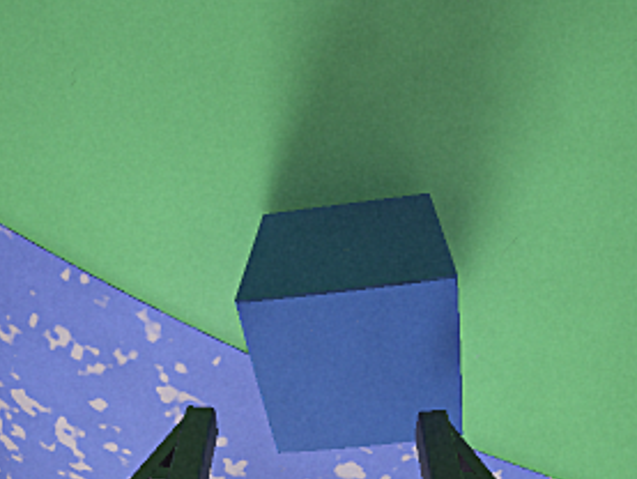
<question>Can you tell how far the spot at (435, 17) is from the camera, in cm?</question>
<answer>Close to 12.7 cm.</answer>
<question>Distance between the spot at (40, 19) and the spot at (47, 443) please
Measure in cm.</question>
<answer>That's roughly 15.4 cm.</answer>
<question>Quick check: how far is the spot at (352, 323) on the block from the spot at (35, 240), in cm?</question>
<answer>About 10.3 cm.</answer>
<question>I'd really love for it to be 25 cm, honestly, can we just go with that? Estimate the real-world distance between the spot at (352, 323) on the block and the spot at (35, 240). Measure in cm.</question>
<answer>Just about 10.3 cm.</answer>
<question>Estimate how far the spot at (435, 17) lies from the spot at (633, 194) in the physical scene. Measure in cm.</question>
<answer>Around 7.4 cm, point to point.</answer>
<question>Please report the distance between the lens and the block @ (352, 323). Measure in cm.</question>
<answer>Its depth is about 11.3 cm.</answer>
